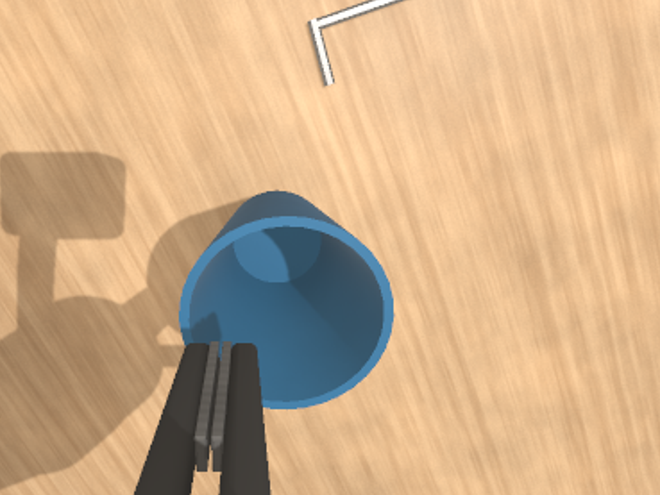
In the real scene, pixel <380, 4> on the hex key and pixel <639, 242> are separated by 16 cm, point to point.
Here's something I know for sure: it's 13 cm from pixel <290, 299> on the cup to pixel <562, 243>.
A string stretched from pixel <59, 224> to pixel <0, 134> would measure 5 cm.
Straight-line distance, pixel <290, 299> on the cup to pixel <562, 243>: 13 cm.
